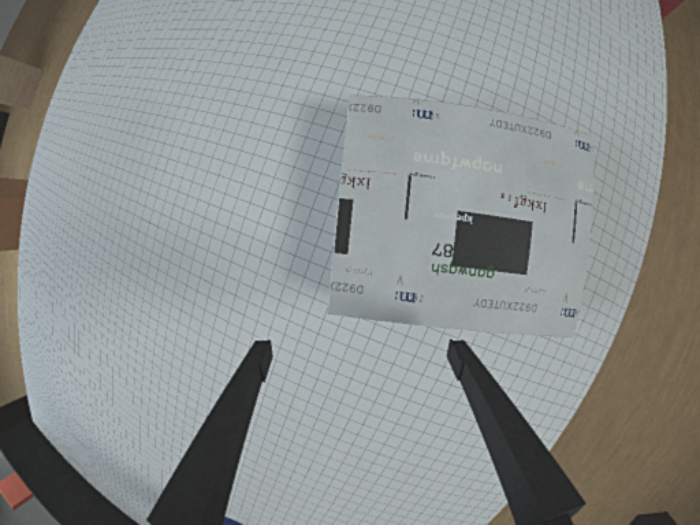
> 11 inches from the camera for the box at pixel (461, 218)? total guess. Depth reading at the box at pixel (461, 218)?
7.5 inches
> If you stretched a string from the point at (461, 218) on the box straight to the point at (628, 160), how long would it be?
8.3 inches
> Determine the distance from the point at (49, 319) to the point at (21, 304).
5.5 inches
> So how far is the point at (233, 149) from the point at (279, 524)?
17.4 inches
